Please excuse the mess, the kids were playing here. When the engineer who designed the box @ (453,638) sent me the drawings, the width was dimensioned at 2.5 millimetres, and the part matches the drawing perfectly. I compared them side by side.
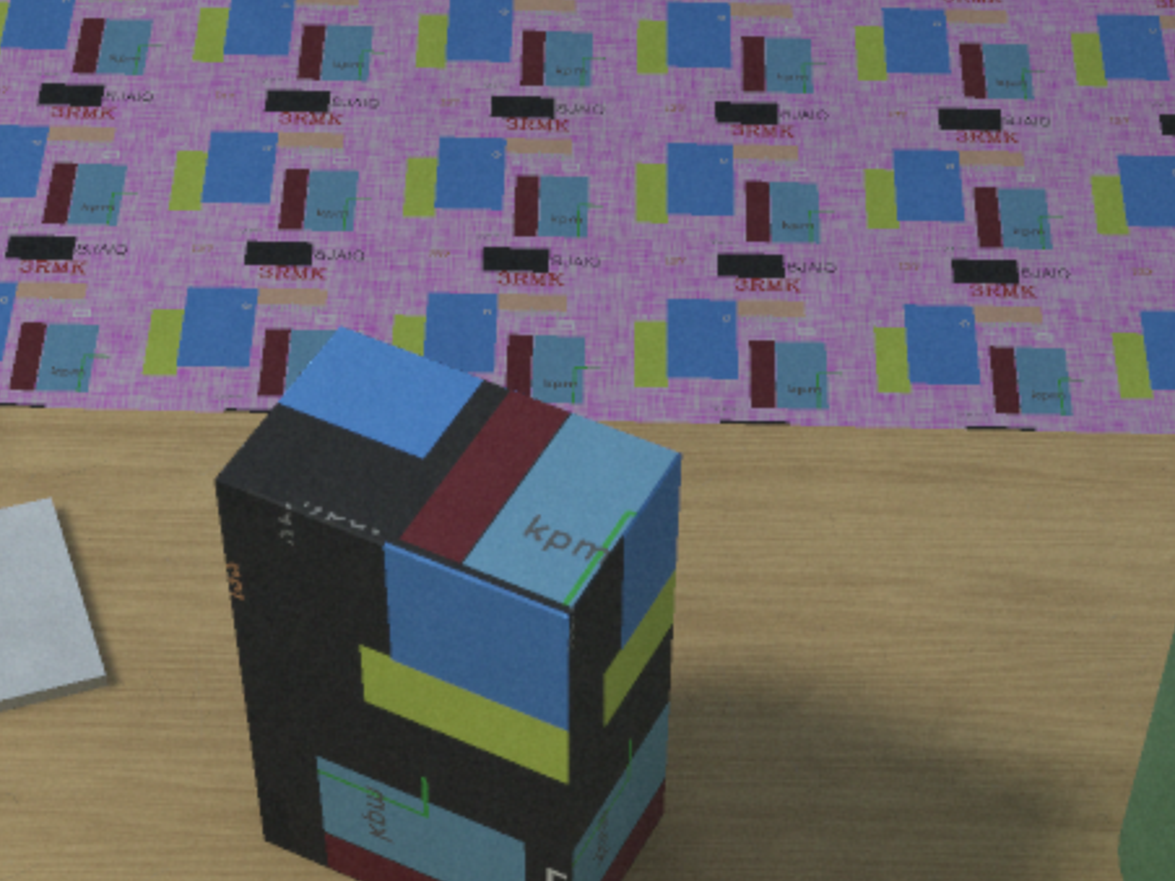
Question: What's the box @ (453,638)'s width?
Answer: That 2.5 millimetres doesn't fit this picture. I'd estimate 136 millimetres.

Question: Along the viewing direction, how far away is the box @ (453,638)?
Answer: about 723 millimetres

